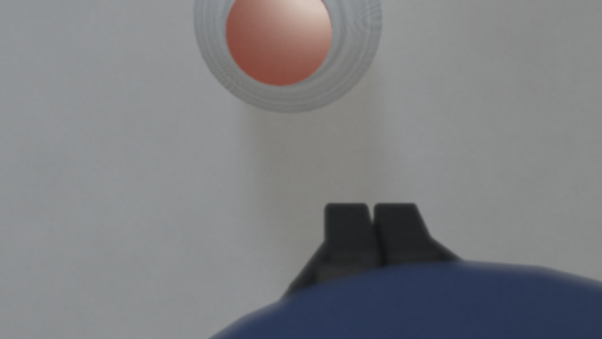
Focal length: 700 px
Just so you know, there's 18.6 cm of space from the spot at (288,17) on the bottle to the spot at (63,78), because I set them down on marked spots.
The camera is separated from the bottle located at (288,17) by 19.7 cm.
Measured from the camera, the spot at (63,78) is 34.6 cm away.
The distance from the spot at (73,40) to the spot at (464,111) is 19.1 cm.
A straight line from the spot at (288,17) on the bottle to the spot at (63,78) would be 18.6 cm long.
